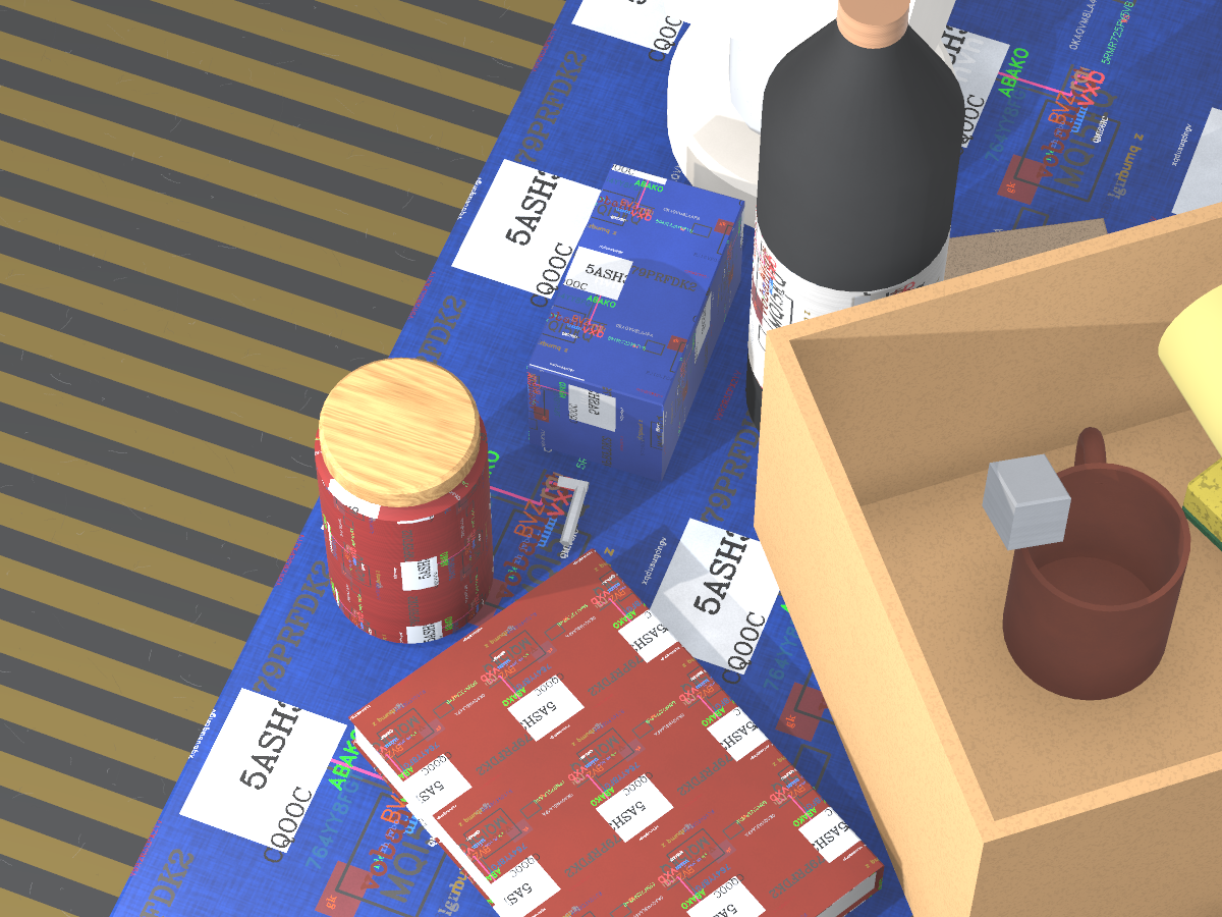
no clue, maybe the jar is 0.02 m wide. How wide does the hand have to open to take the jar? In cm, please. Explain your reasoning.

Distance from the camera ≈ 175.0 cm
Edges: (321, 506), (489, 494)
Apparent size = √((489 − 321)² + (506 − 494)²) = 168 px
Focal length ≈ 3930 px
True size = distance from the camera × apparent size / focal length = 175.0 × 168 / 3930 = 7.5 cm
